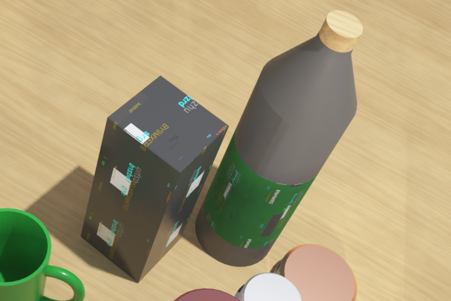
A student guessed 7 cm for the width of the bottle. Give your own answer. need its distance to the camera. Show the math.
Real size ~ 8.5 cm
Endpoints: (243, 111), (324, 162)
Apparent size = sqrt((324 - 243)**2 + (162 - 111)**2) = 96 px
Focal length ~ 730 px
Distance = focal length * real size / apparent size = 730 * 8.5 / 96 = 64.6 cm
